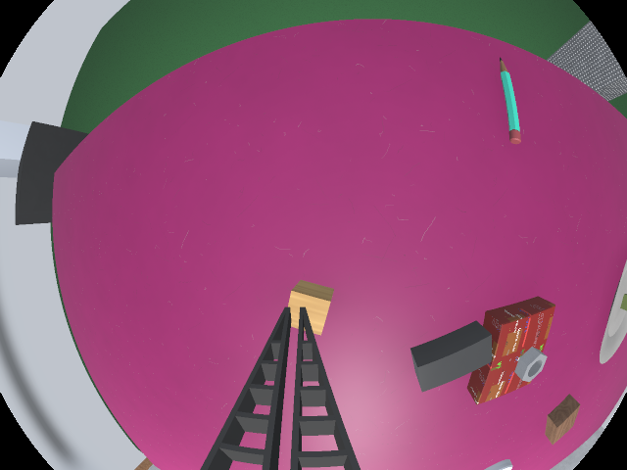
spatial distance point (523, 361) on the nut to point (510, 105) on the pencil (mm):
206
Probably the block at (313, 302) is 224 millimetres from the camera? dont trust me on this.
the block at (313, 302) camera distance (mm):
126
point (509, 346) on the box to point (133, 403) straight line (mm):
604
